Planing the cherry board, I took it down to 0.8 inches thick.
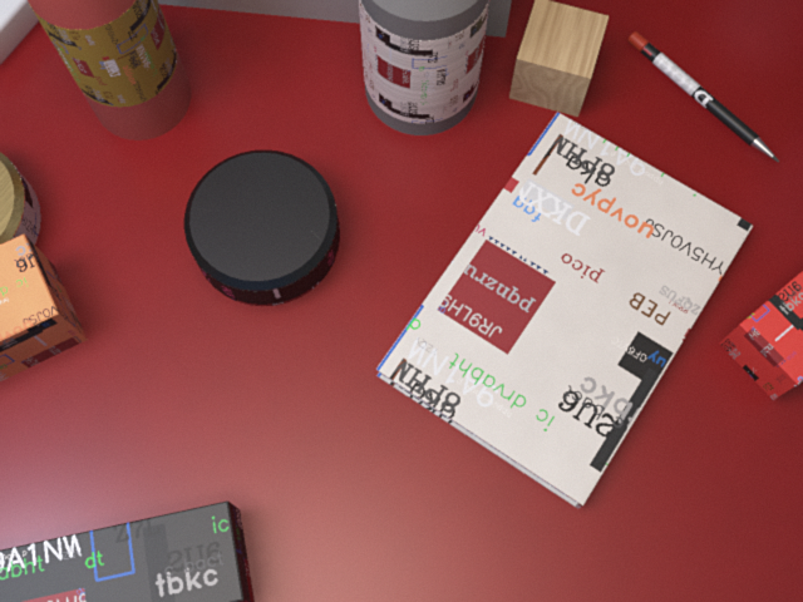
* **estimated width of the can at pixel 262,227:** 3.3 inches
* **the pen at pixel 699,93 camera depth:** 23.3 inches
